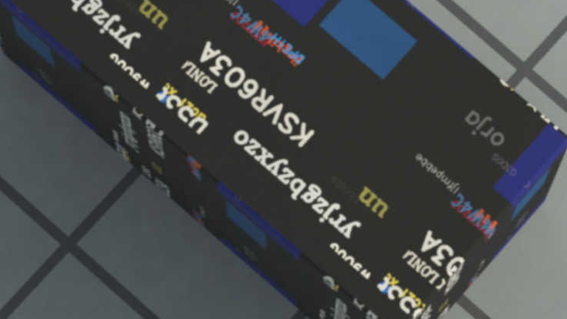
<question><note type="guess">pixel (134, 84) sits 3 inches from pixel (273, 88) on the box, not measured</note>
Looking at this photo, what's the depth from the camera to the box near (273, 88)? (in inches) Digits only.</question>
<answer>29.9</answer>
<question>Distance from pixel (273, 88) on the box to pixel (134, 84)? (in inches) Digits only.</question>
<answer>1.3</answer>
